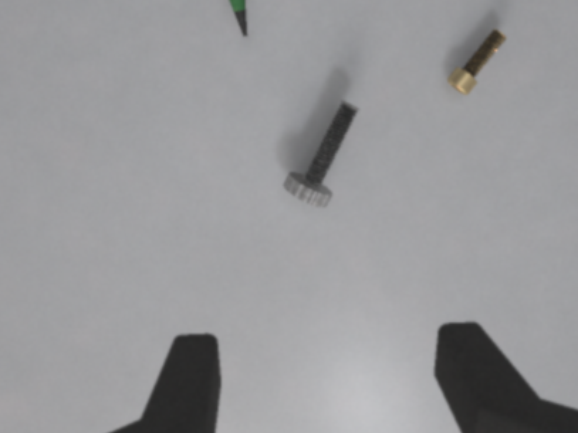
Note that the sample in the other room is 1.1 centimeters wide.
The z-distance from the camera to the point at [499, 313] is 30.2 centimeters.
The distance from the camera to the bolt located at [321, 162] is 25.3 centimeters.
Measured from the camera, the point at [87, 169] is 26.6 centimeters away.
